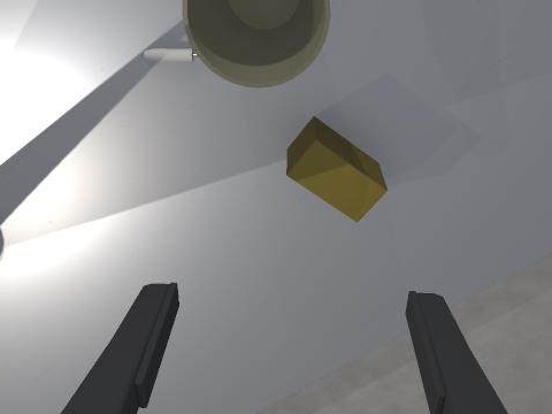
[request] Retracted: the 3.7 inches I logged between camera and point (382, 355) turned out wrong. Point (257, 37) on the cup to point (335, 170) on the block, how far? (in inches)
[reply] 4.7 inches
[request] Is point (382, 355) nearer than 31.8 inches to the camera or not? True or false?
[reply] false
